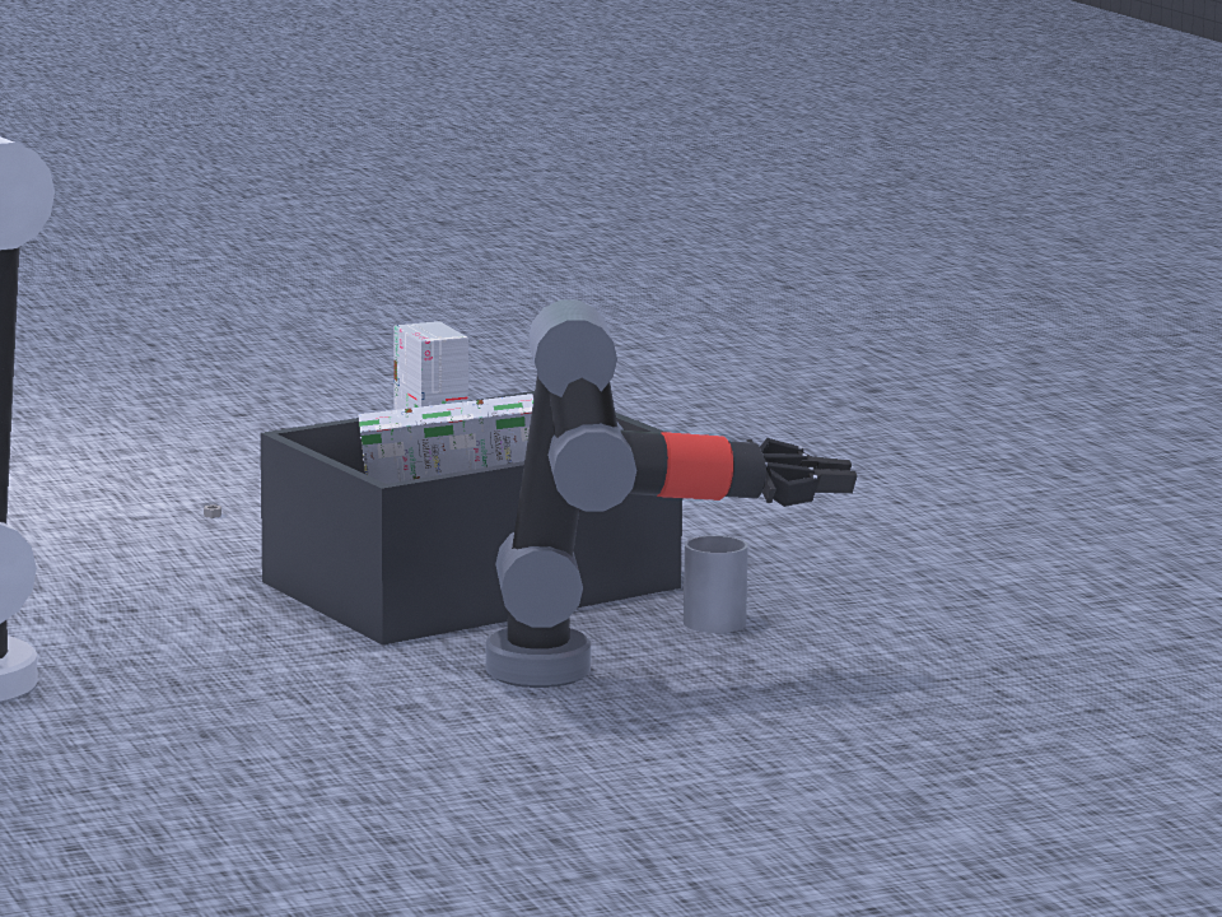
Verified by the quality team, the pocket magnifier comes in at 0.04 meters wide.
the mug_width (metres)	0.07
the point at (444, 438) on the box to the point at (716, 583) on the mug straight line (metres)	0.33
